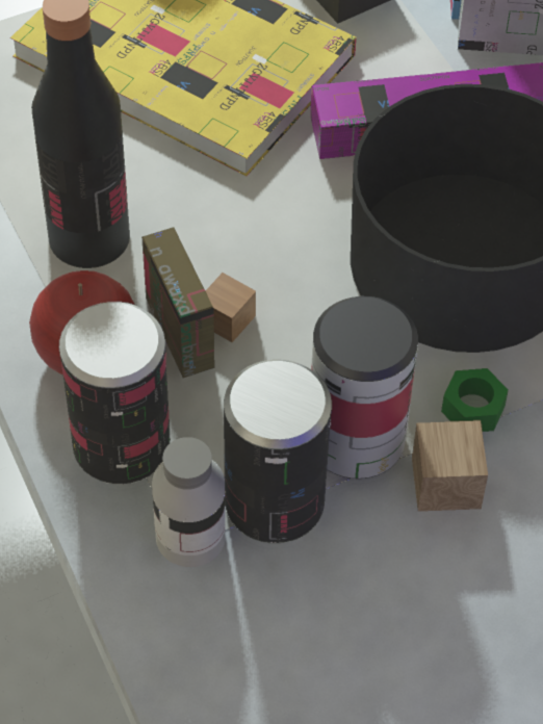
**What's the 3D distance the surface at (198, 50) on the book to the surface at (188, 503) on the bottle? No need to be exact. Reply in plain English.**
That's roughly 18 inches.

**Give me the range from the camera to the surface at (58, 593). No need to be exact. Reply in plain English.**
Roughly 79 inches from the viewpoint.

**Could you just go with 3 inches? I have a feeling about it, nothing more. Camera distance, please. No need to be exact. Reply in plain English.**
Maybe 79 inches.

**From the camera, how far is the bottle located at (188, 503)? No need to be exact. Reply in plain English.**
46 inches from the camera.

